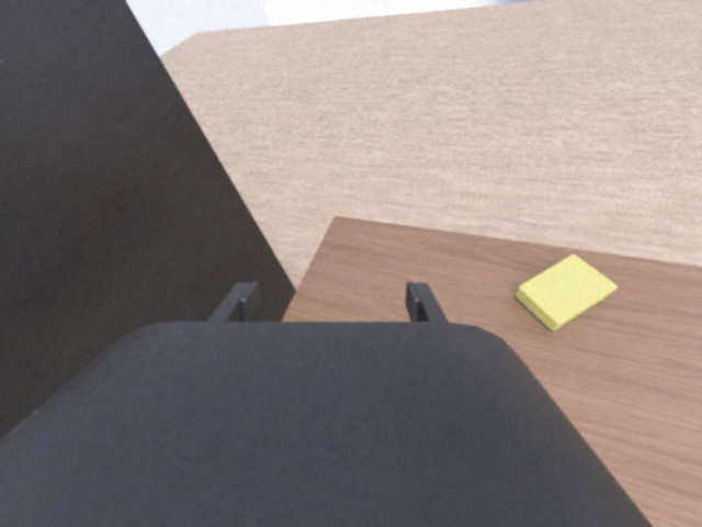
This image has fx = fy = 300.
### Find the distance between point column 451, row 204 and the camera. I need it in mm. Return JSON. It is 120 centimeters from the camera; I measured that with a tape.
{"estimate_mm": 1200}

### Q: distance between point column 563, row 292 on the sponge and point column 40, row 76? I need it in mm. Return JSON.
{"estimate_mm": 546}

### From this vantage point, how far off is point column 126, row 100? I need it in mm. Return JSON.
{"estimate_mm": 337}

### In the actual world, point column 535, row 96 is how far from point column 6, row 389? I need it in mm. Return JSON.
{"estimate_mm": 2078}

